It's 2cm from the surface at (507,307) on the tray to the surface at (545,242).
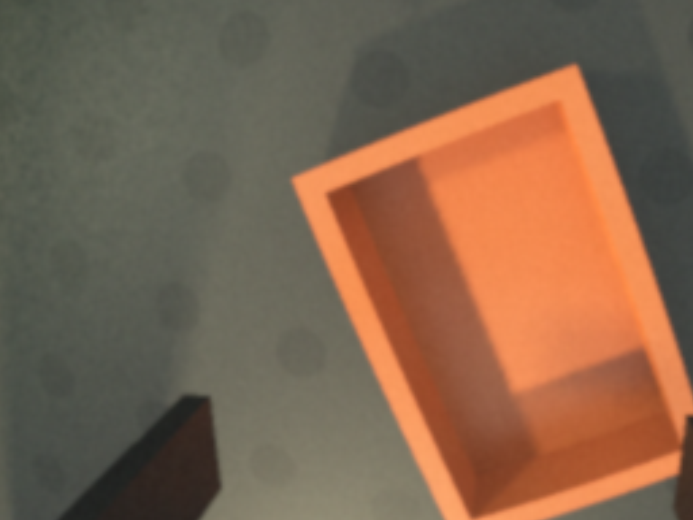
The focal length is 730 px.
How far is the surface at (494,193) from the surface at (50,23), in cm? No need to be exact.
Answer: 14cm
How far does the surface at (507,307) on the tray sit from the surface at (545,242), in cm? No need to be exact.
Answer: 2cm
